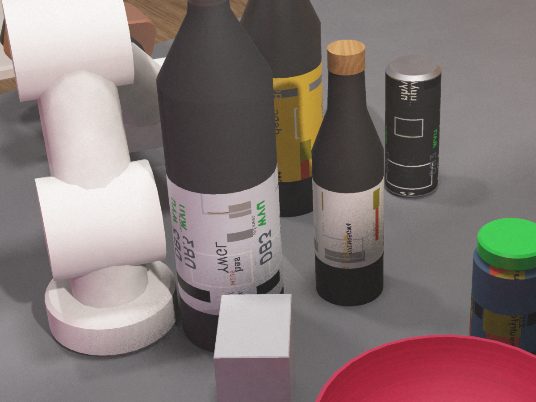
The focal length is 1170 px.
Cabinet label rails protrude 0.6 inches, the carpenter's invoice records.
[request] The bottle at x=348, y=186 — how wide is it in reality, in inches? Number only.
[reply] 2.3
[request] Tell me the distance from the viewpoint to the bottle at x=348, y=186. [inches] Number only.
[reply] 37.5
